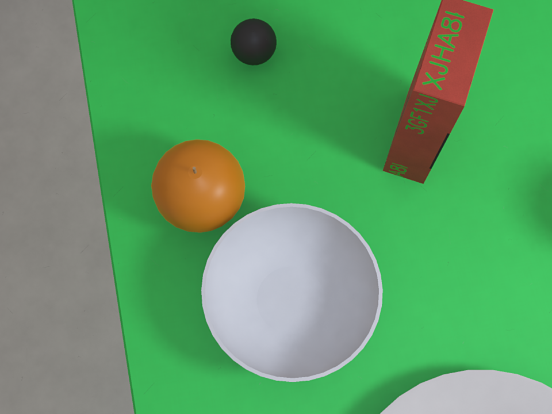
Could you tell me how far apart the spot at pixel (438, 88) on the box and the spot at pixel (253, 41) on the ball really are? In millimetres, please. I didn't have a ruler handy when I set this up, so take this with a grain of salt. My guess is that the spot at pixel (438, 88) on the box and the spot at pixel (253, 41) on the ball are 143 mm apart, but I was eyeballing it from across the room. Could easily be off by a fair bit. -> 222
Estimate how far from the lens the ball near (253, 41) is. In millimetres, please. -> 805
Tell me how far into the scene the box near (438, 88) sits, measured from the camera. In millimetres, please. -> 643
